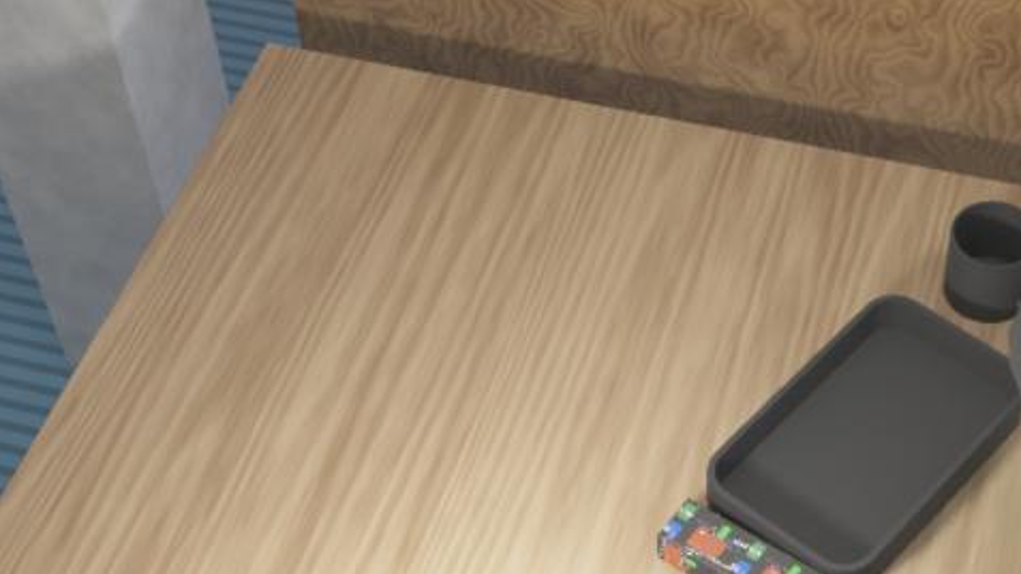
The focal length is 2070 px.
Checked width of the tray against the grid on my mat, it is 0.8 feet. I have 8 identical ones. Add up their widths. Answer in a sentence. That would be 6.4 feet.
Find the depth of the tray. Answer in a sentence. Seen from the camera, the tray lies at a depth of 8.2 feet.
